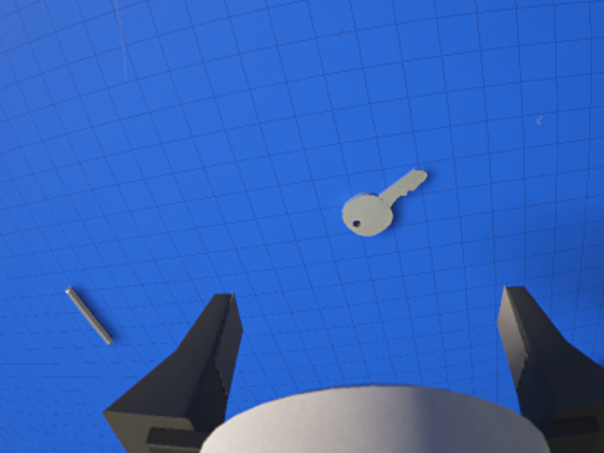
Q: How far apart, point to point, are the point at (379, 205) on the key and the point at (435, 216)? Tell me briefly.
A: approx 2.8 centimetres
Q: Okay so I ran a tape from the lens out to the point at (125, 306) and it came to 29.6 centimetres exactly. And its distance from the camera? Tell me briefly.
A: 29.6 centimetres.
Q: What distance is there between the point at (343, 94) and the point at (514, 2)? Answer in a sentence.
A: It comes to 7.8 centimetres.
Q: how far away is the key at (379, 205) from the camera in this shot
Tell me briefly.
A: Depth: 23.3 centimetres.
